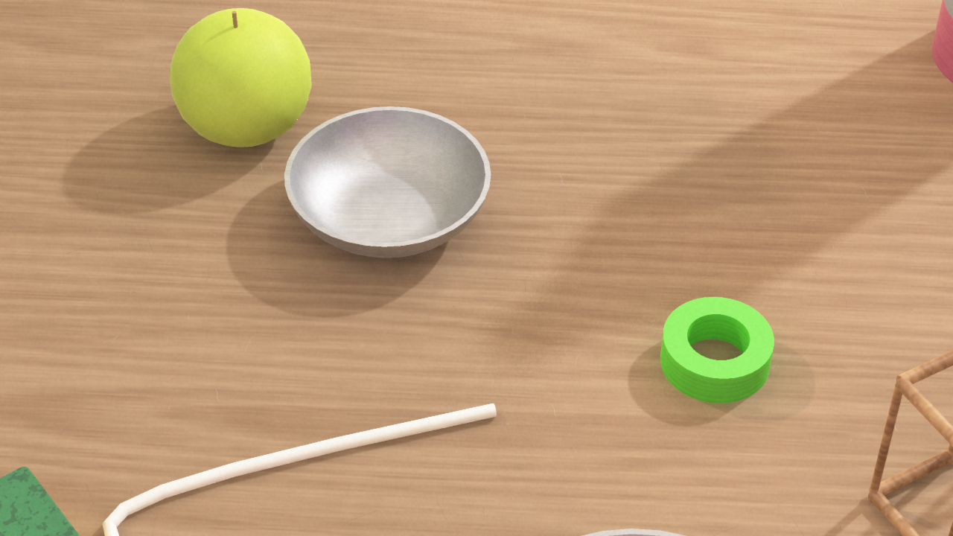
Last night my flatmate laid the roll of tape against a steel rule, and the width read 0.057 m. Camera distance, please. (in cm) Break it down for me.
Actual span ~ 5.7 cm (from the question)
Endpoints: (662, 341), (771, 359)
Span in the image = sqrt((771 - 662)**2 + (359 - 341)**2) = 110 px
Focal length ~ 1930 px
Depth = focal length * actual span / span in the image = 1930 * 5.7 / 110 = 100.0 cm
